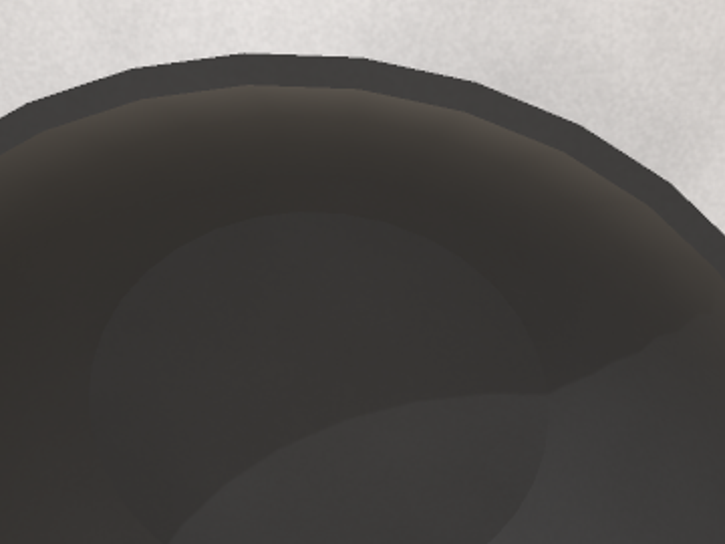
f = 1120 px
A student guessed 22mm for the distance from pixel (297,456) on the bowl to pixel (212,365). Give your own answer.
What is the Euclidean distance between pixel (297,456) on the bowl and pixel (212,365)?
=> 19mm
